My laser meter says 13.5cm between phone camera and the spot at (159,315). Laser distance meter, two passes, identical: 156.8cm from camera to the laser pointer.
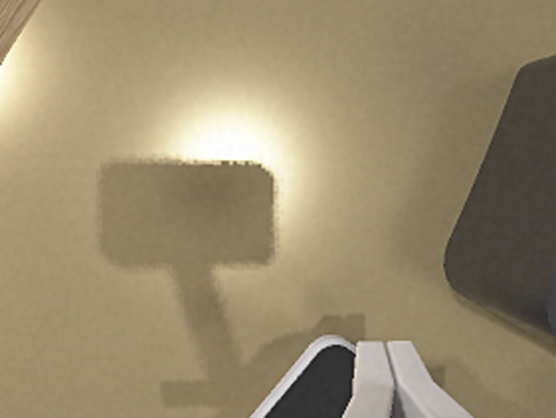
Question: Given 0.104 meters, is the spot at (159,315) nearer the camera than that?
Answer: No.

